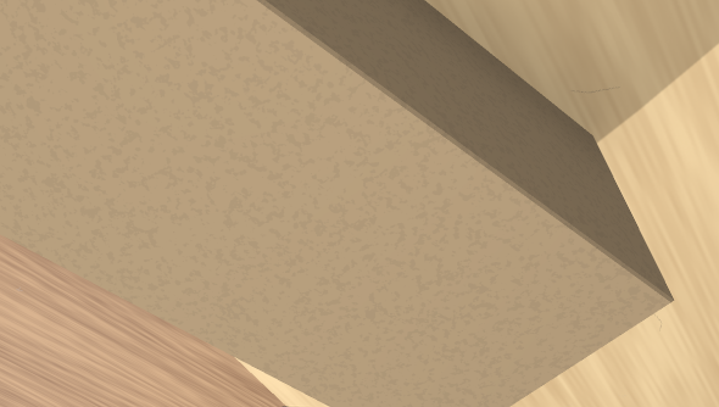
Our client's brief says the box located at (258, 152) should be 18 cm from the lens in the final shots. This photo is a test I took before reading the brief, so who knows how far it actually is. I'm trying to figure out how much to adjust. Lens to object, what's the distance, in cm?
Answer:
16.3 centimetres
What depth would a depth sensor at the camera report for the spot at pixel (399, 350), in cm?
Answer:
20.2 centimetres
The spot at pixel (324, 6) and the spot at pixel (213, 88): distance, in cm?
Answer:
3.4 centimetres
